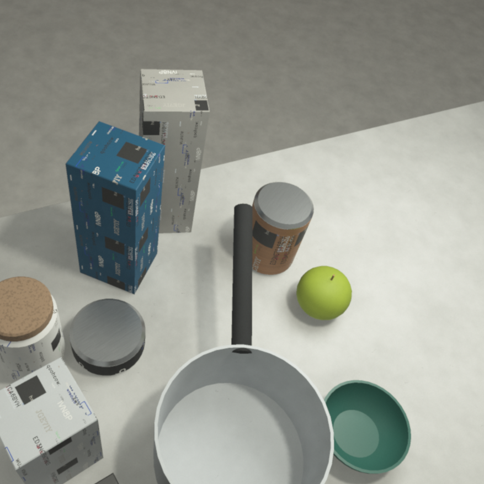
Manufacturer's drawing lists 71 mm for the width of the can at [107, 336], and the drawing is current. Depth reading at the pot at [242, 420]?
524 mm

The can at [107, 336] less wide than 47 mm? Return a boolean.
false

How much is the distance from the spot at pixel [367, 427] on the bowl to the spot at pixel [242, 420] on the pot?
124 mm

